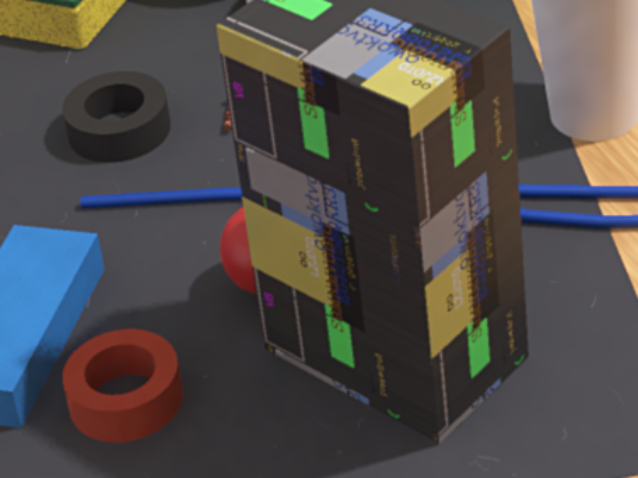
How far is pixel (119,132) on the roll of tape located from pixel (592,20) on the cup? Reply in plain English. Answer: The vector from pixel (119,132) on the roll of tape to pixel (592,20) on the cup has a length of 252 mm.
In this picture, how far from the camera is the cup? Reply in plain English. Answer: In camera coordinates, the cup has a depth of 1012 mm.
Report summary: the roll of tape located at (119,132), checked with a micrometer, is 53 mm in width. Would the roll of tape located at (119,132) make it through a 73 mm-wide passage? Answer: Yes
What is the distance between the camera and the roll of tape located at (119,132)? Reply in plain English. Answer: The camera sees the roll of tape located at (119,132) at a depth of 1062 mm.
